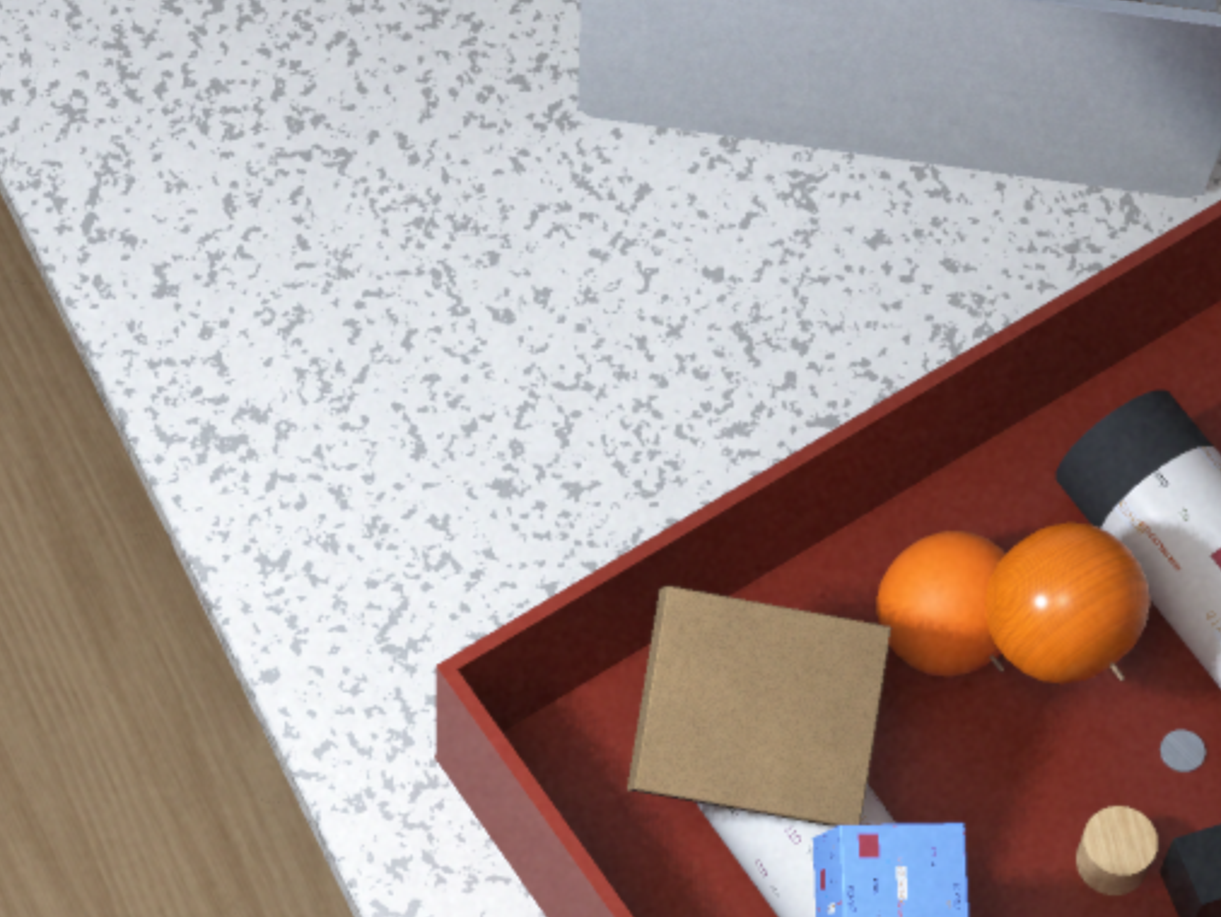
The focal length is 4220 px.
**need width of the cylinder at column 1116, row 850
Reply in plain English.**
I'd put it at 4 cm.

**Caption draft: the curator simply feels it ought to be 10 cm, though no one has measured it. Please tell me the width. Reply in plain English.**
About 4 cm across.

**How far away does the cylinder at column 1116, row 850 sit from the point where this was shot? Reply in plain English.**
It's roughly 215 cm from the lens.

